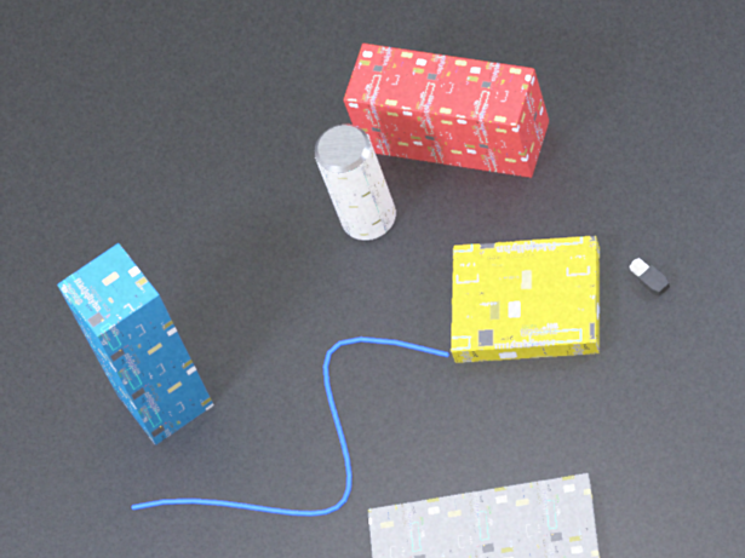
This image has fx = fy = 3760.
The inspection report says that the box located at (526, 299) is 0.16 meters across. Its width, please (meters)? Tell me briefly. The true width of the box located at (526, 299) is 0.16m.
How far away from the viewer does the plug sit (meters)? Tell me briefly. Seen from the camera, the plug lies at a depth of 4.11m.
